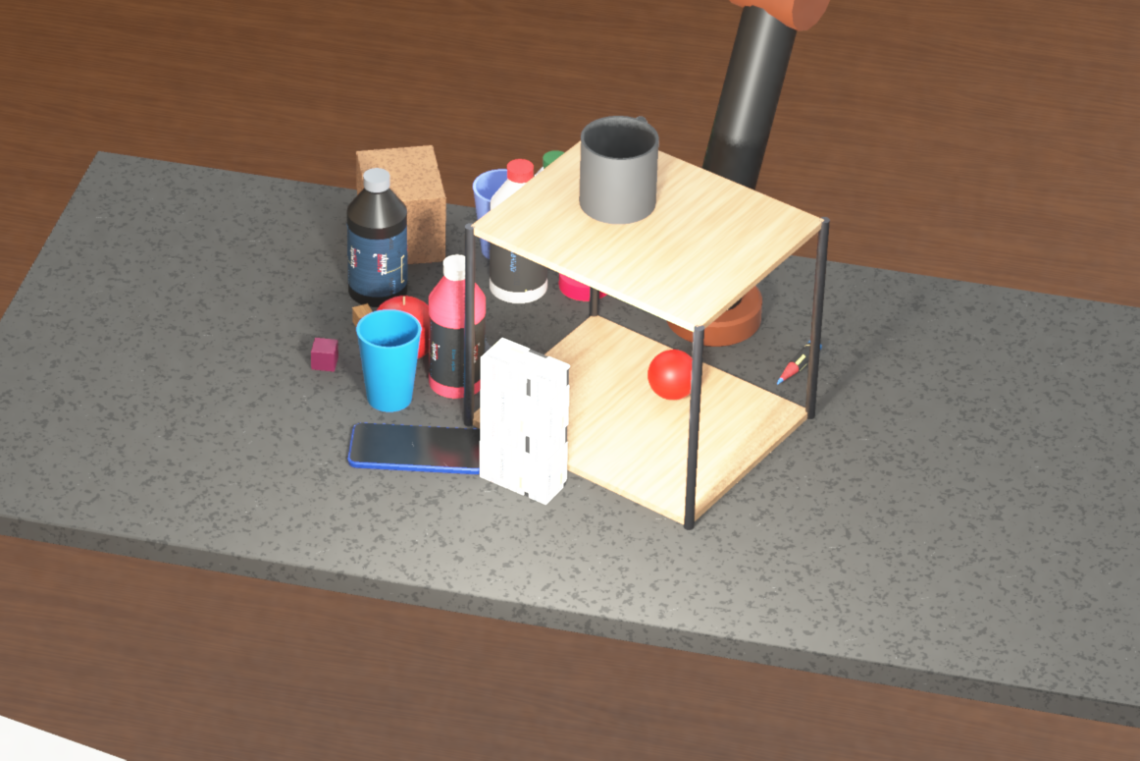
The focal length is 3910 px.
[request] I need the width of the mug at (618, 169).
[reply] approx. 0.08 meters
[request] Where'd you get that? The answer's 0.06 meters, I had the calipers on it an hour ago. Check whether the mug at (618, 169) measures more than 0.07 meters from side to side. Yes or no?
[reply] no
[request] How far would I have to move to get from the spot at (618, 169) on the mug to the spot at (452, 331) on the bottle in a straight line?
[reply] approx. 0.23 meters
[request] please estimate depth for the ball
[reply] approx. 3.19 meters
